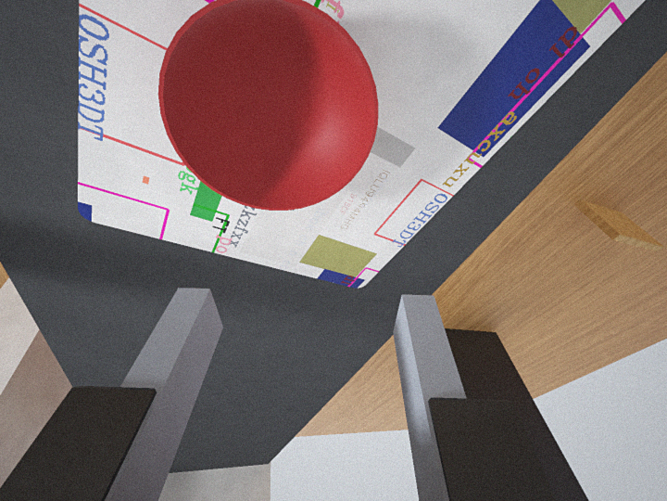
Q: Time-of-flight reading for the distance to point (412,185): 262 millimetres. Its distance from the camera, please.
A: Along the camera's viewing axis, point (412,185) is 262 millimetres out.
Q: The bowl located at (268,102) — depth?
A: The camera is separated from the bowl located at (268,102) by 195 millimetres.
